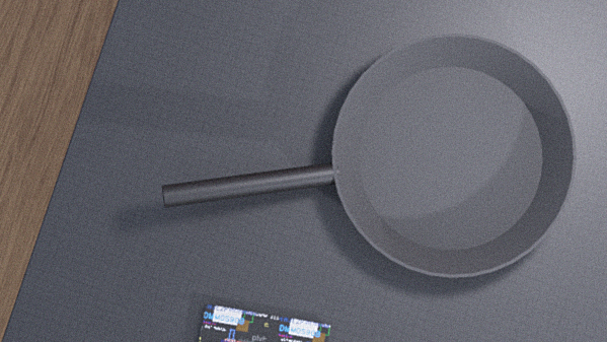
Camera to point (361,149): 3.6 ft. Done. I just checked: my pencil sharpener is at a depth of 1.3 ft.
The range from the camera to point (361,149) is 3.6 ft.
